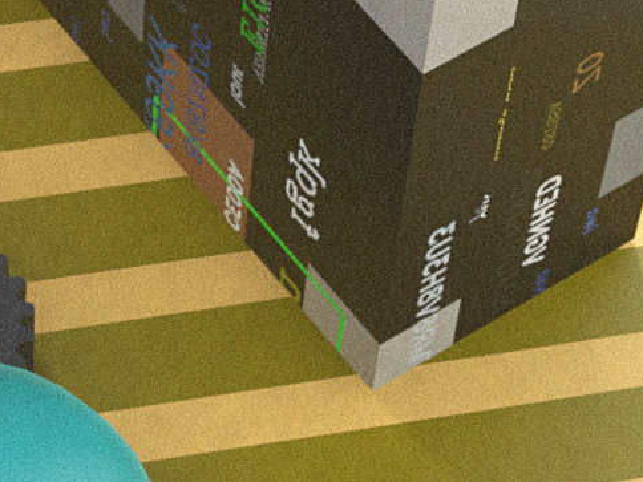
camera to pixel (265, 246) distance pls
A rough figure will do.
approx. 0.59 meters
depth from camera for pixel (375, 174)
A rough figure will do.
approx. 0.54 meters
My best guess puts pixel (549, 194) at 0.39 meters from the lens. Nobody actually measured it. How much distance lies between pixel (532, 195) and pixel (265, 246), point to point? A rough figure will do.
approx. 0.05 meters
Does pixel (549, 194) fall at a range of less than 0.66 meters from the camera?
yes
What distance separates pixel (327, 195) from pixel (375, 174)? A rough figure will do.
approx. 0.02 meters
